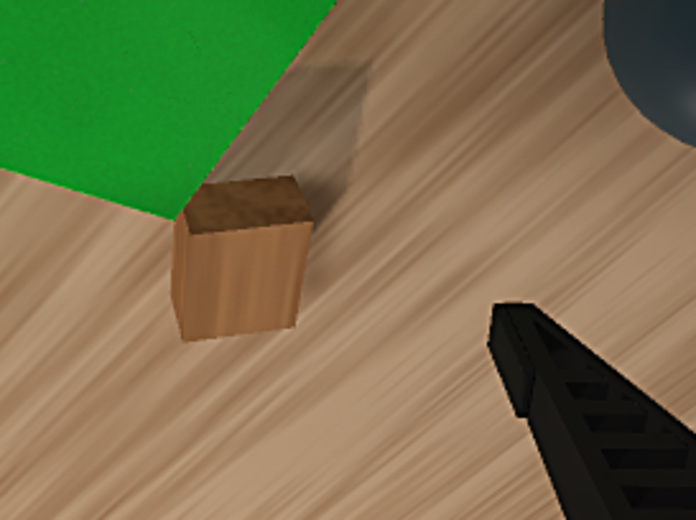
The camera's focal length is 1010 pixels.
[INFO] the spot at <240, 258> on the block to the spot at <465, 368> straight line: 11.5 cm
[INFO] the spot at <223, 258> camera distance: 23.3 cm
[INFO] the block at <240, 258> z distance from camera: 23.4 cm
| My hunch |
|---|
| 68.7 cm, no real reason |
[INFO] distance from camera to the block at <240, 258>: 23.4 cm
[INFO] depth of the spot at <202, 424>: 30.5 cm
